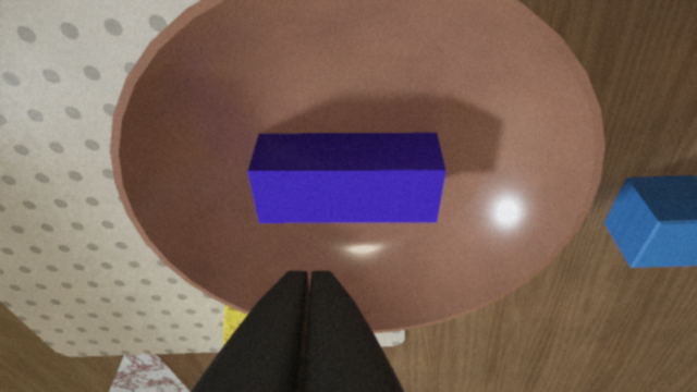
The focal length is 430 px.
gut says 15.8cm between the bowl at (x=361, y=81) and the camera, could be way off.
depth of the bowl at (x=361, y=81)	17.6cm.
